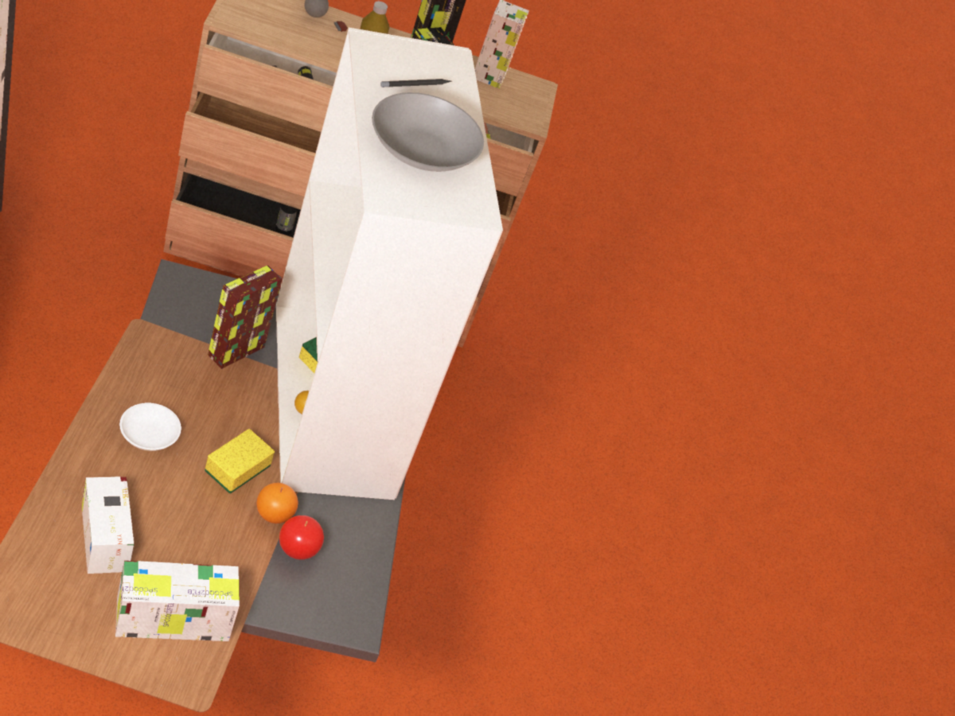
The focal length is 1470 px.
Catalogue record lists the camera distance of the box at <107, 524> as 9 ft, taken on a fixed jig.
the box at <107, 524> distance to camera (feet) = 9
